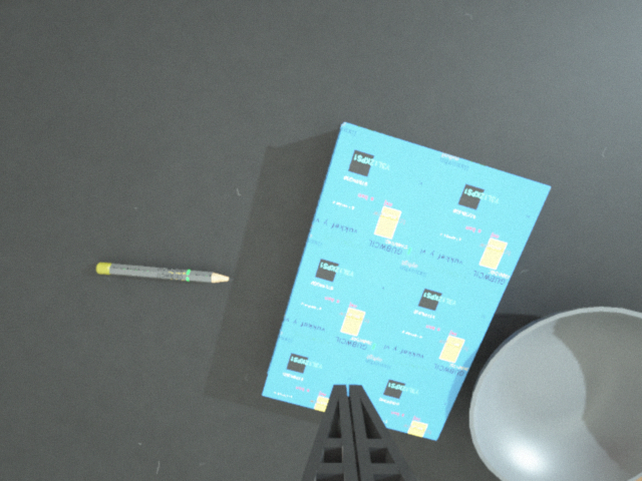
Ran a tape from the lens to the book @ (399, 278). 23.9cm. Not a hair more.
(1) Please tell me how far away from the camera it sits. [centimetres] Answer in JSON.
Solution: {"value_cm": 23.9}
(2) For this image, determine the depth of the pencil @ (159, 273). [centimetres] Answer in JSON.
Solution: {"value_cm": 25.9}
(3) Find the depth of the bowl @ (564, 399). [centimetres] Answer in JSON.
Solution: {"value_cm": 28.6}
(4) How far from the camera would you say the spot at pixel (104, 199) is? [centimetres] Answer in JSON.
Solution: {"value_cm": 25.4}
